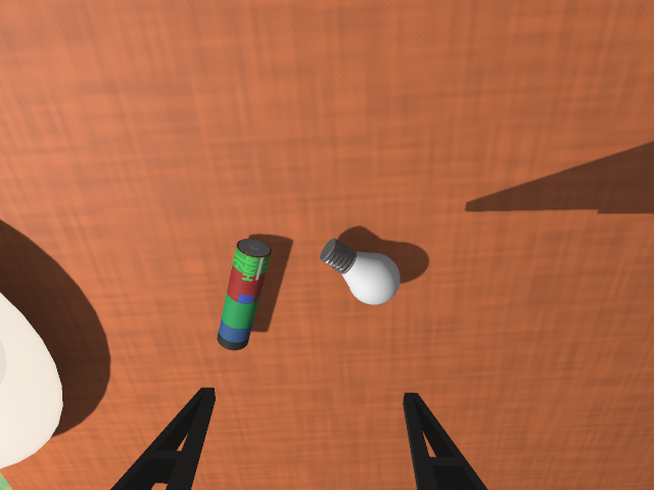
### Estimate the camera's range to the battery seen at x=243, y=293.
21.7 centimetres

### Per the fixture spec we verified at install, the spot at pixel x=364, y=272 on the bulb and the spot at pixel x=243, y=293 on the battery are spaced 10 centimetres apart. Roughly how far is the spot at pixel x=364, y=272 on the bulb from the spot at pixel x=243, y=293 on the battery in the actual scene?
10 centimetres

